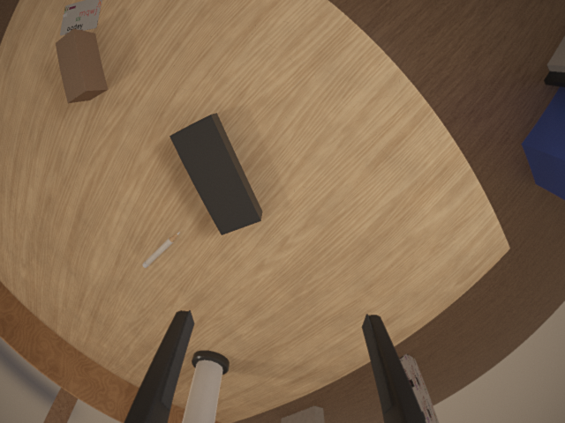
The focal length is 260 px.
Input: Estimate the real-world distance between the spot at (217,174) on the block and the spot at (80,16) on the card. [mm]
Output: 352 millimetres.
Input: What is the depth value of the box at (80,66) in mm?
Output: 229 millimetres.
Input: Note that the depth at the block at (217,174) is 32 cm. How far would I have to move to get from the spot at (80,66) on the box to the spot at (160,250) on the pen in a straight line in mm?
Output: 308 millimetres.
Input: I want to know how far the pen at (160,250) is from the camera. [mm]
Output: 394 millimetres.
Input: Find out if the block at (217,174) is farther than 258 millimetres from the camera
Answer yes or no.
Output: Yes.
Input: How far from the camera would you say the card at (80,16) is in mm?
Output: 235 millimetres.
